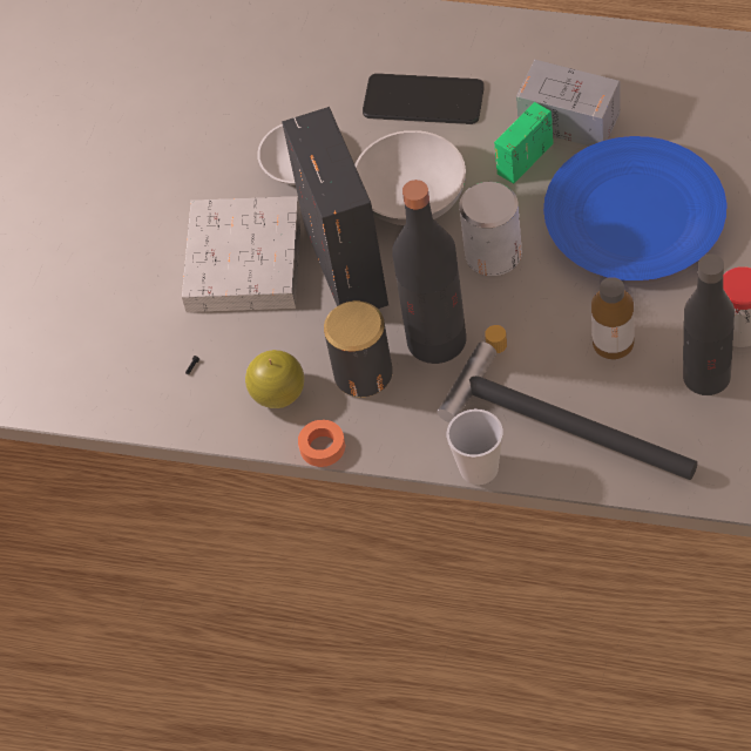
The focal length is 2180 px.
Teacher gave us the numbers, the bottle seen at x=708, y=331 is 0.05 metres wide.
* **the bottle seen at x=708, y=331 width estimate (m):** 0.05
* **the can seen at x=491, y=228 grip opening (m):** 0.06
